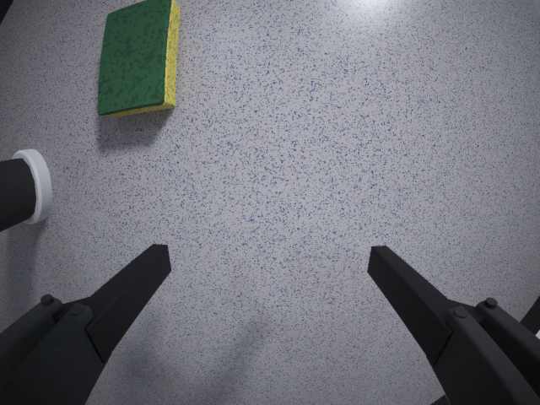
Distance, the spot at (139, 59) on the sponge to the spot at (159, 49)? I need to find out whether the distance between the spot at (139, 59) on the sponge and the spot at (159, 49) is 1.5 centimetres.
1.8 centimetres
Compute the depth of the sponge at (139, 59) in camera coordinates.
13.4 centimetres
